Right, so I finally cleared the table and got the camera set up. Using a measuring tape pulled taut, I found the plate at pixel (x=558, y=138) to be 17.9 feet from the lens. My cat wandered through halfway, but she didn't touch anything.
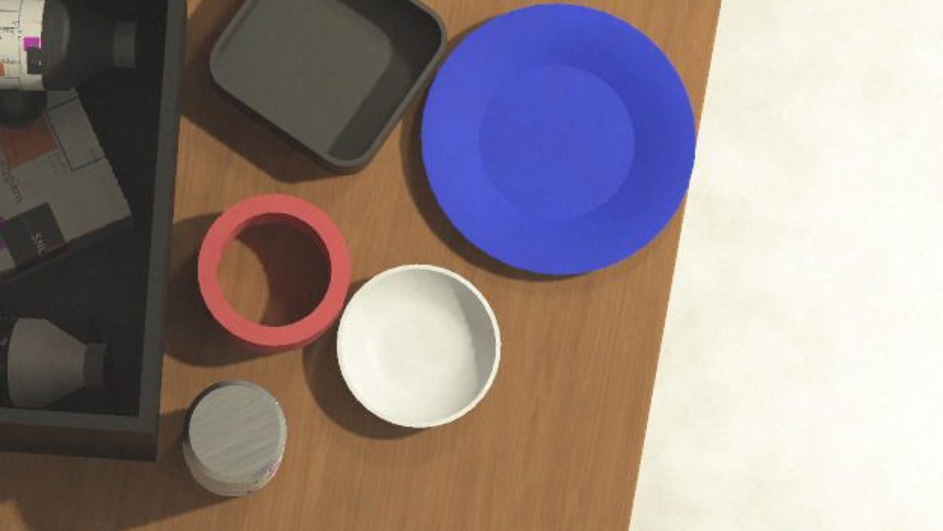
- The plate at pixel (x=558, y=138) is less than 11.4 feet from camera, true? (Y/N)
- N.
